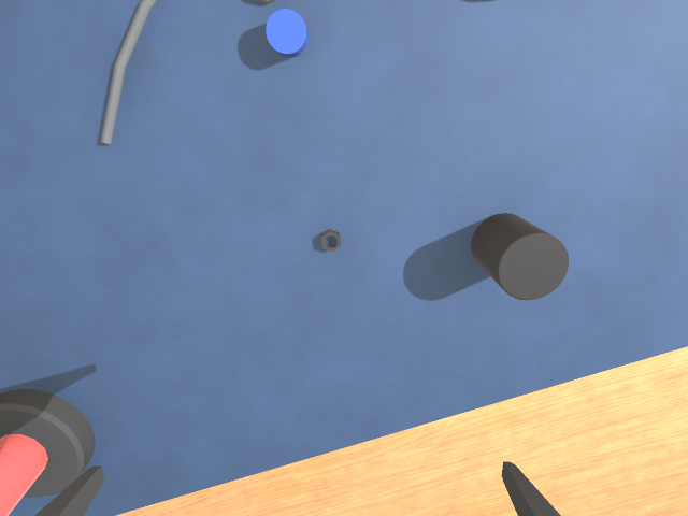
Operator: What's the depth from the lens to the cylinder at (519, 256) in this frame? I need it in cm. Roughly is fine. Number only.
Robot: 25
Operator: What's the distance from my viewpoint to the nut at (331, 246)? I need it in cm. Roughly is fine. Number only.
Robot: 29
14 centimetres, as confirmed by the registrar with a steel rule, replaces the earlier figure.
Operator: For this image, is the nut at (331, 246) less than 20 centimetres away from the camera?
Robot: yes
